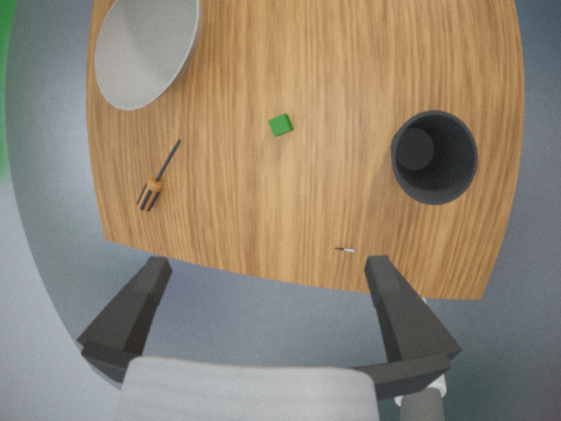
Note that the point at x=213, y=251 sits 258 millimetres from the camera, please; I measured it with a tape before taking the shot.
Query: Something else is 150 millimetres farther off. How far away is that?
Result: 408 millimetres.
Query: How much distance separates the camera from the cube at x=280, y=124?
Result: About 183 millimetres.
